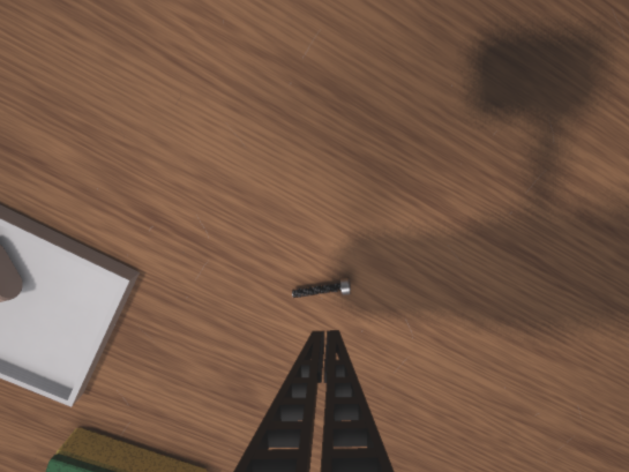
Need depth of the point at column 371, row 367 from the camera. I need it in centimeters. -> 25.4 centimeters from the camera.
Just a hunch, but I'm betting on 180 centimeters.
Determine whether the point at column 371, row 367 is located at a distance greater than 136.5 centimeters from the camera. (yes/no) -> no
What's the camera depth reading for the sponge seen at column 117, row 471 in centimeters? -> Estimated at 27.5 centimeters.
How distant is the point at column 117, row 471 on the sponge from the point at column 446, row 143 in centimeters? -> They're about 31.6 centimeters apart.
